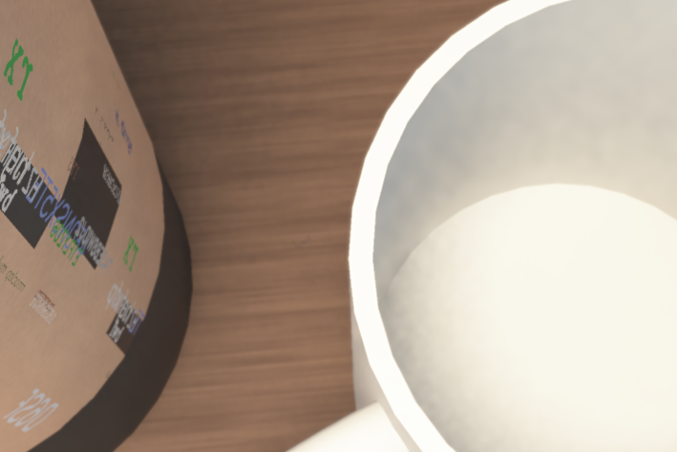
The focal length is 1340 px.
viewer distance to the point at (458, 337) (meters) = 0.255
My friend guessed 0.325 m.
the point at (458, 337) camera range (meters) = 0.255
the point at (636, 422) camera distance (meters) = 0.25
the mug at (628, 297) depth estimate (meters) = 0.257
